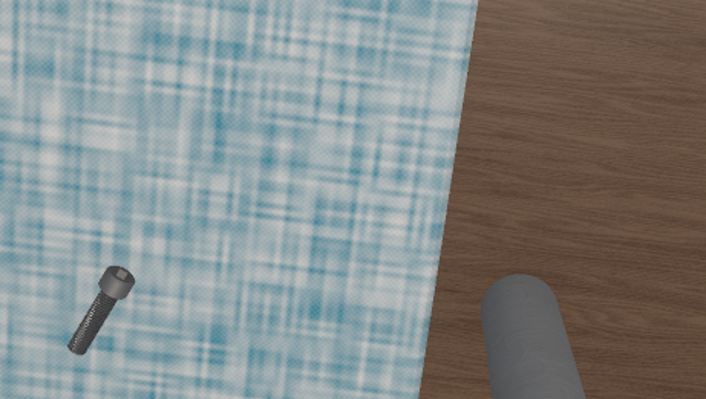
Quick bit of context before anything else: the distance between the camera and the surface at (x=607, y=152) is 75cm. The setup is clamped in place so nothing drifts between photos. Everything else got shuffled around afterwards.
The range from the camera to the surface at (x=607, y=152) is 75cm.
